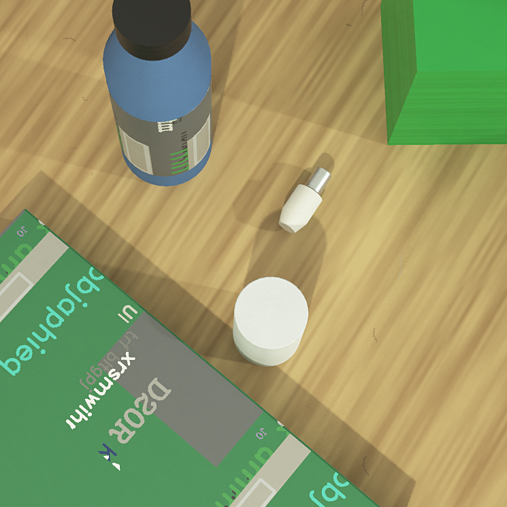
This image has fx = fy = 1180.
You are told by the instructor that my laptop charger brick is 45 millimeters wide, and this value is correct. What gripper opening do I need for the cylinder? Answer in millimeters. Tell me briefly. 32 millimeters wide.
